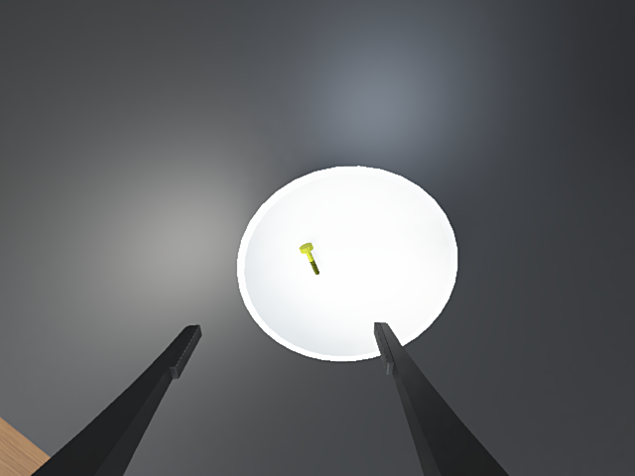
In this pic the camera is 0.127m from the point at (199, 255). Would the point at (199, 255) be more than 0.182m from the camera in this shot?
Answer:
no
